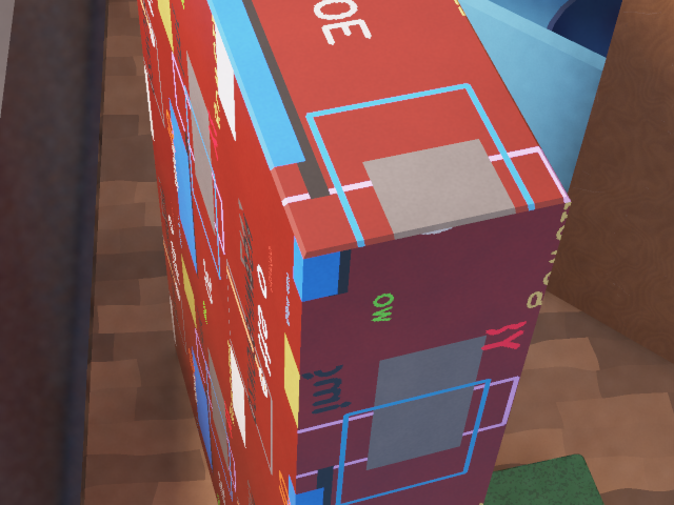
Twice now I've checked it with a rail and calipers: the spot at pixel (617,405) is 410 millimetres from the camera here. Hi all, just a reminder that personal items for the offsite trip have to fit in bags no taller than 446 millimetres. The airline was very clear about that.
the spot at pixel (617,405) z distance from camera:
410 millimetres
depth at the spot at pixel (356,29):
191 millimetres
